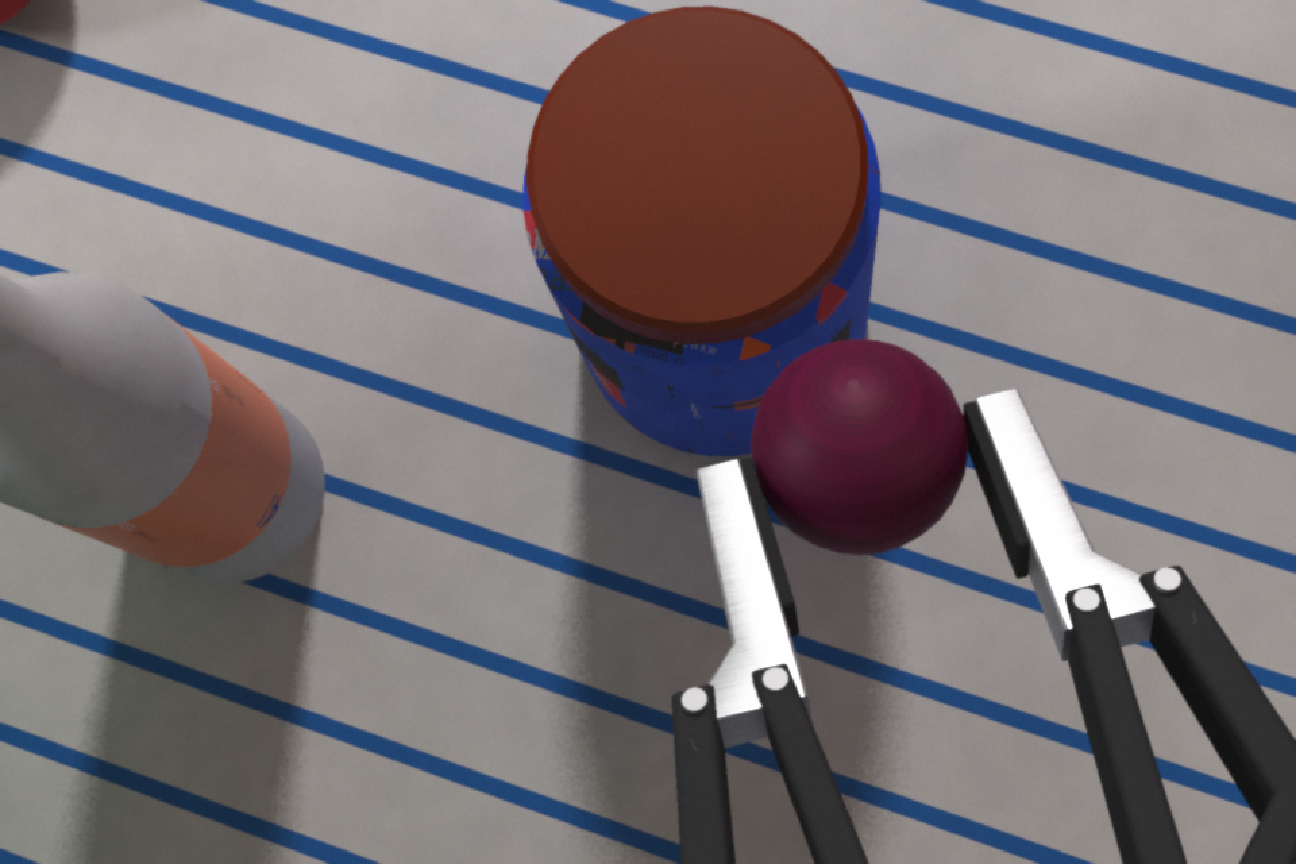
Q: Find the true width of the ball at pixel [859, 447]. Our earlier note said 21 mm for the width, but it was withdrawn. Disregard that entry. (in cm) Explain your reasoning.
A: Distance ≈ 37.0 cm
Endpoints: (757, 477), (962, 416)
Size in pixels = √((962 − 757)² + (477 − 416)²) = 214 px
Focal length ≈ 1910 px
True size = distance × size in pixels / focal length = 37.0 × 214 / 1910 = 4.1 cm
